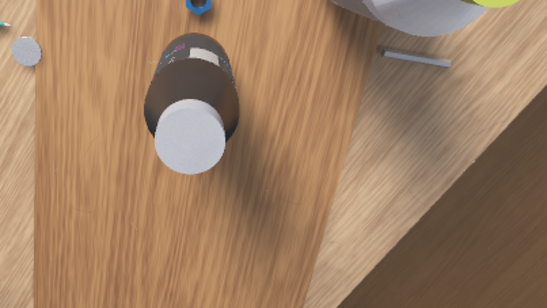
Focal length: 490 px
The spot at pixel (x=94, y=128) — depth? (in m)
about 0.342 m
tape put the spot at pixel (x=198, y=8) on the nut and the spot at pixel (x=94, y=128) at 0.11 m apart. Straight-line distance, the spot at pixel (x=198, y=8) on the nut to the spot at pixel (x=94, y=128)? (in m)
0.11 m
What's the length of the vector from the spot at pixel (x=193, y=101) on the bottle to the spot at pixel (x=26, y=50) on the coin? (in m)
about 0.167 m
